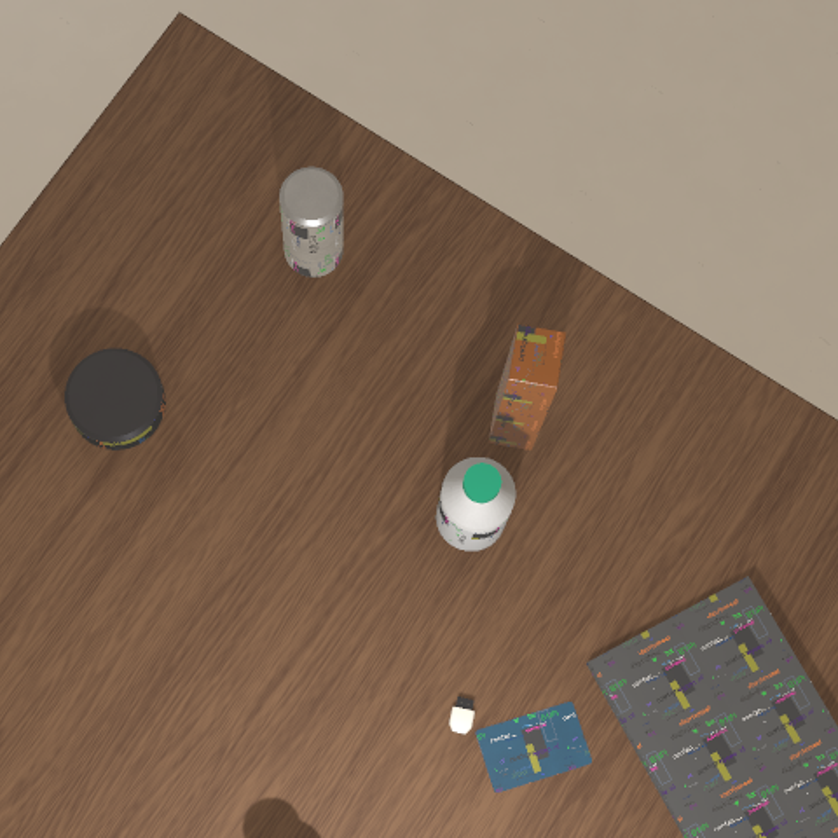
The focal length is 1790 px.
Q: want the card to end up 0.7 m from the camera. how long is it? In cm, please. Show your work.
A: Distance from the camera ≈ 149.7 cm
Edge pixels: (486, 761), (583, 731)
Size in the image = √((583 − 486)² + (761 − 731)²) = 102 px
Real size = distance from the camera × size in the image / focal length = 149.7 × 102 / 1790 = 8.5 cm
